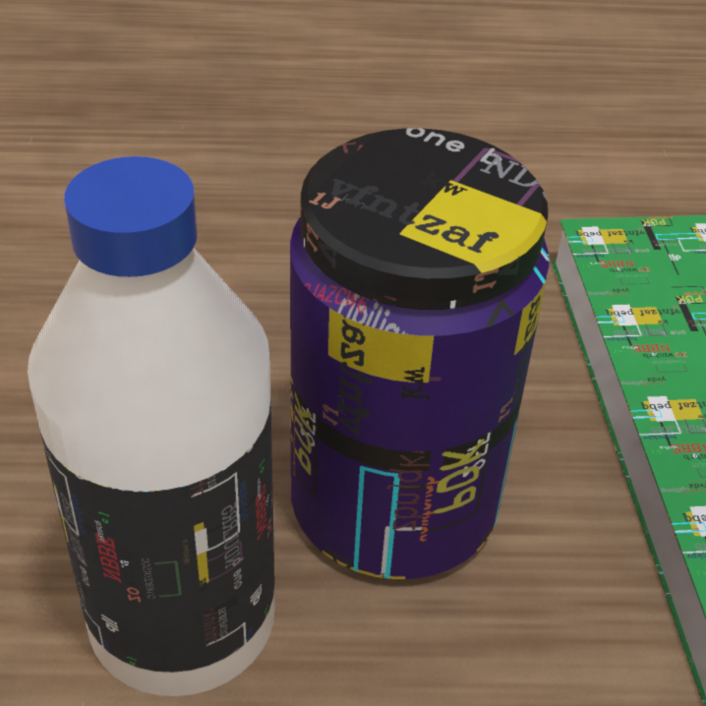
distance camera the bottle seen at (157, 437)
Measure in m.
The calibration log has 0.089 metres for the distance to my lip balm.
0.273
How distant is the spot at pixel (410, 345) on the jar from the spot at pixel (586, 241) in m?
0.211
